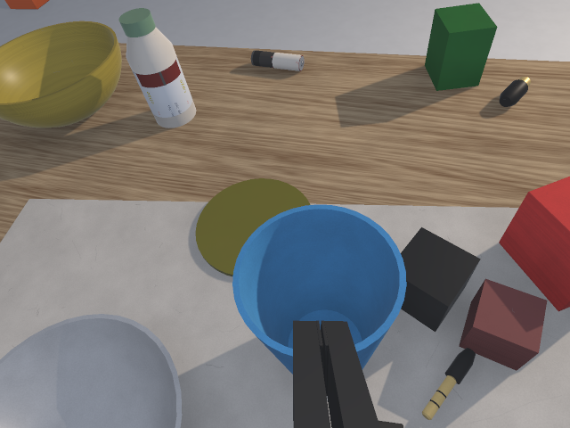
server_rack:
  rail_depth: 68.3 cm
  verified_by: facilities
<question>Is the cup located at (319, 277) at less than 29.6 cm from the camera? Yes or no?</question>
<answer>yes</answer>
